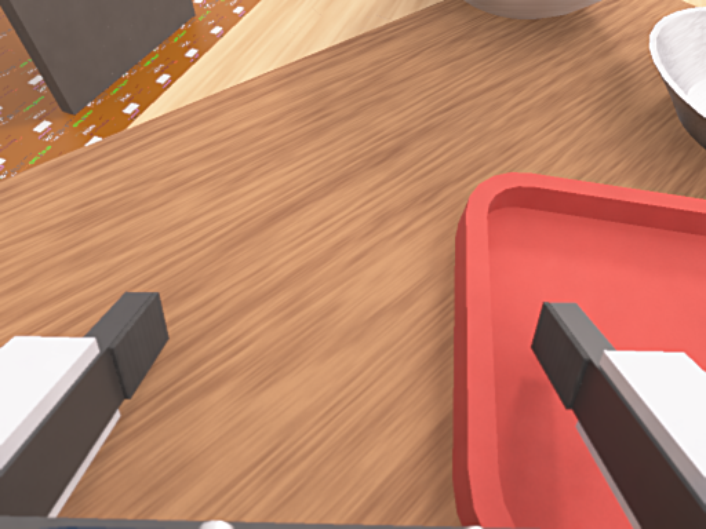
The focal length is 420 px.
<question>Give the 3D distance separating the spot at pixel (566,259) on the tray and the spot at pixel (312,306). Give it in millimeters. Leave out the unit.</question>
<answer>91</answer>
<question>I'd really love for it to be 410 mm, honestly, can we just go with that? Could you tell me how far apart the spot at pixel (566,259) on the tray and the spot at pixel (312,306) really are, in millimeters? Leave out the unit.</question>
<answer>91</answer>
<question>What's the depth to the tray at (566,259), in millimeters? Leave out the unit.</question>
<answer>150</answer>
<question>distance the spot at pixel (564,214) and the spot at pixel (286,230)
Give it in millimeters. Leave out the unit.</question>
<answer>106</answer>
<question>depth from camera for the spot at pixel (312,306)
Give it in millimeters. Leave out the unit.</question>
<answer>136</answer>
